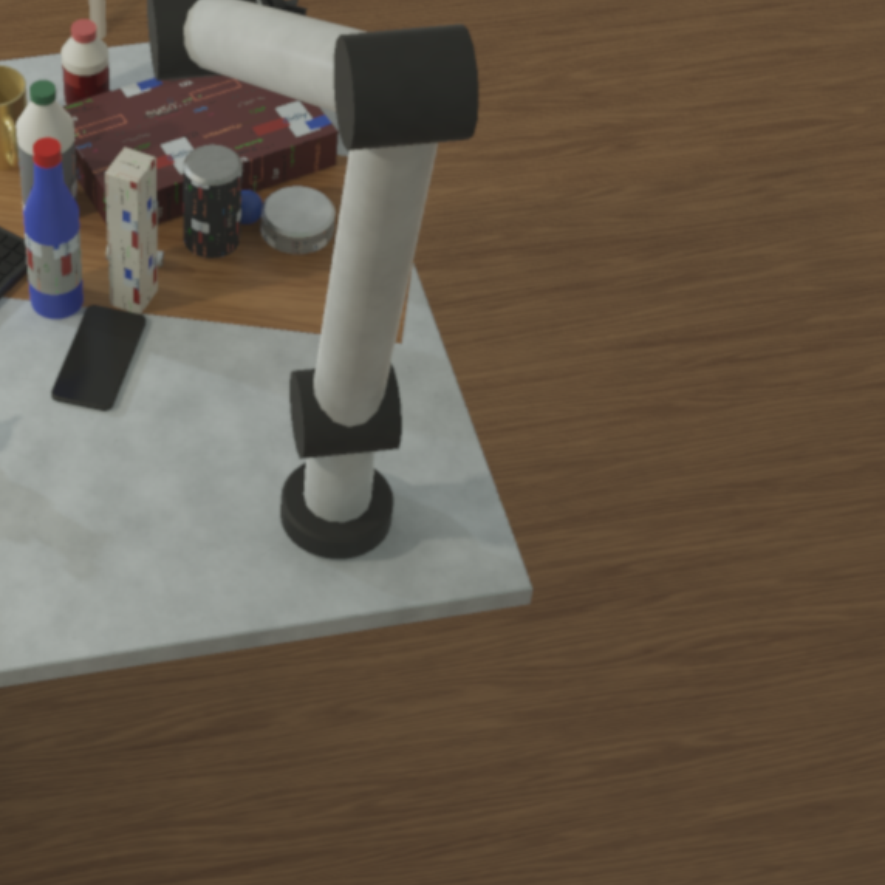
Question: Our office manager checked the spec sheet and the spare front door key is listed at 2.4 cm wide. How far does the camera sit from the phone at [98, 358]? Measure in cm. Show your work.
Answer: Real span ~ 7.1 cm
Endpoints: (70, 346), (127, 369)
Span in pixels = sqrt((127 - 70)**2 + (369 - 346)**2) = 61 px
Focal length ~ 2150 px
Distance = focal length * real span / span in pixels = 2150 * 7.1 / 61 = 250.2 cm
